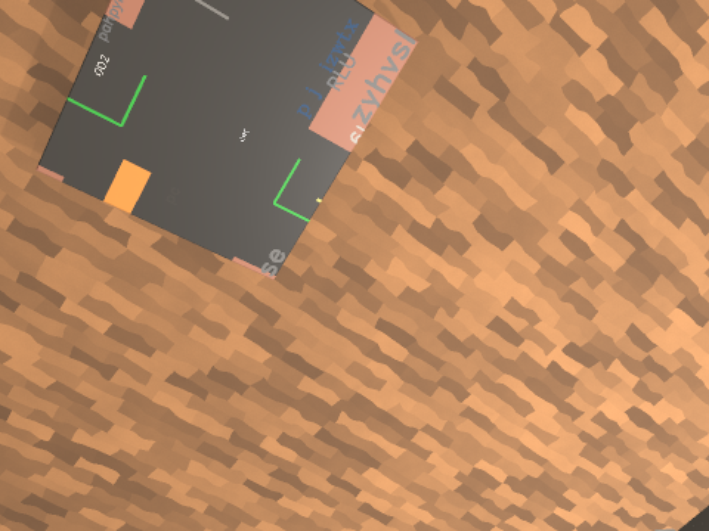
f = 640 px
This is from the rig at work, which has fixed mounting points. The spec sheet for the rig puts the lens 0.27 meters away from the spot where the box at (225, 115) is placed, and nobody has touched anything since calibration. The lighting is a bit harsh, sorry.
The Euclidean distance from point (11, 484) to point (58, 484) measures 0.026 meters.
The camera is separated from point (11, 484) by 0.357 meters.
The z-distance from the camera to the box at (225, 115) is 0.27 meters.
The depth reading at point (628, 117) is 0.331 meters.
